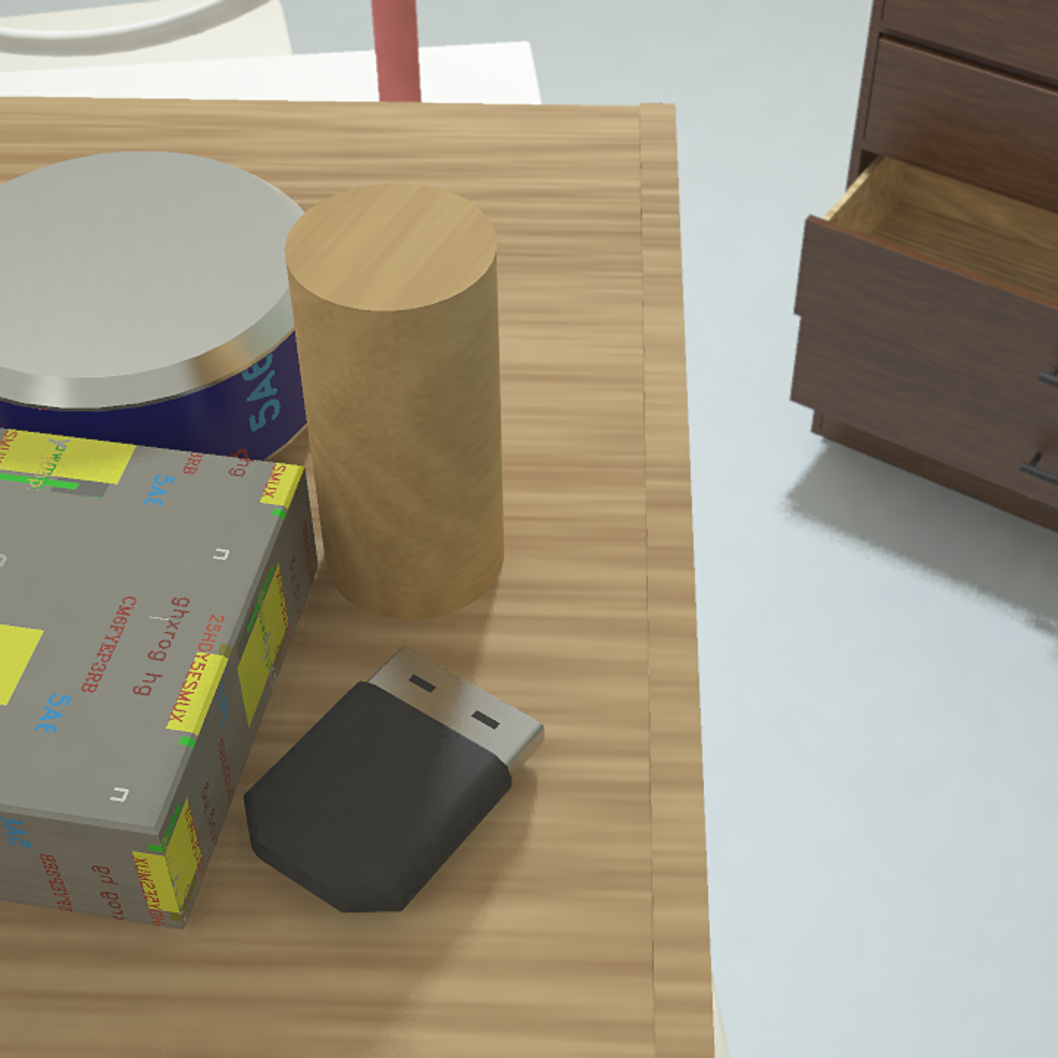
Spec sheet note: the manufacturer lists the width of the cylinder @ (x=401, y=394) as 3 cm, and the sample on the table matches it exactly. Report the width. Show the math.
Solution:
True size ≈ 3.0 cm, as given
There's nothing to calculate: the width is 3.0 cm.
